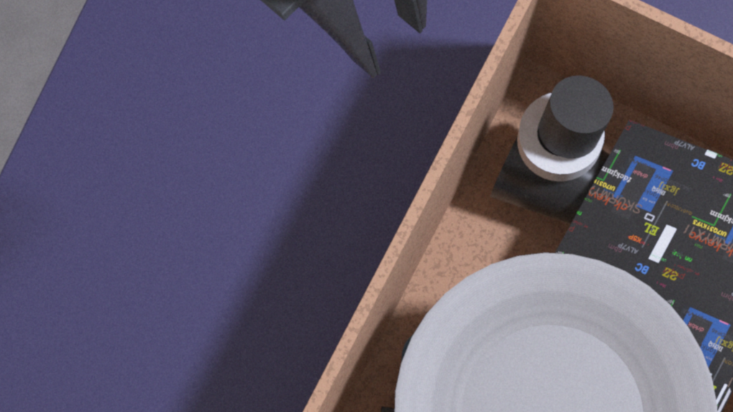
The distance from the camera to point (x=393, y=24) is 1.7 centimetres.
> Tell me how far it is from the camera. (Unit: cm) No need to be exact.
About 117 centimetres, going by the photo. Is 1.7 centimetres a typo?
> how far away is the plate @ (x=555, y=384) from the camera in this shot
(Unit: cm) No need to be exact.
Approx. 99 centimetres.
